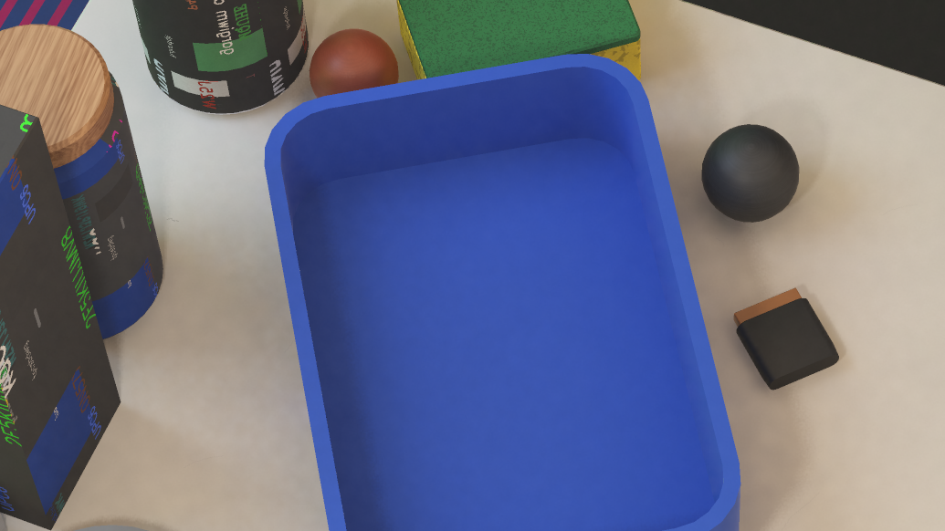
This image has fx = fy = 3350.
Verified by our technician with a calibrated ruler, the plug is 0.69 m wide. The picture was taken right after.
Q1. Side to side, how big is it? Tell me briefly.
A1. About 0.03 m, going by the photo. Is 0.69 m a typo?

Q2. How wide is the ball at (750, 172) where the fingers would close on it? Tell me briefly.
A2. 0.04 m or so.

